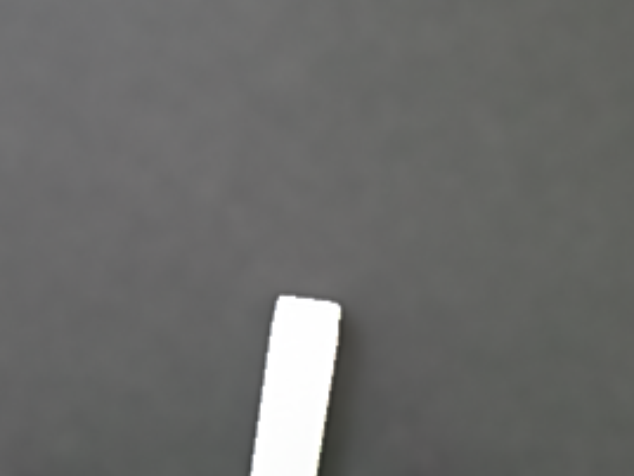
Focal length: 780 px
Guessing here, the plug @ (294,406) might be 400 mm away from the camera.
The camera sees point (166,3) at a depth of 148 mm.
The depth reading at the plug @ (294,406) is 153 mm.
